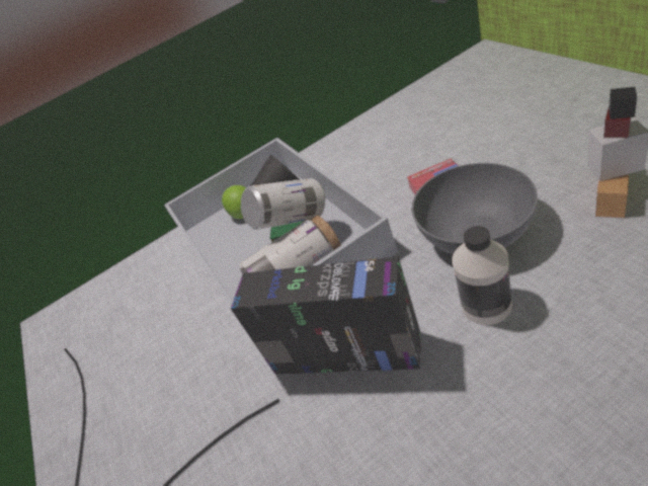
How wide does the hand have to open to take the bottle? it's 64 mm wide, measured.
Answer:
64 mm
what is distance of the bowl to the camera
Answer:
825 mm
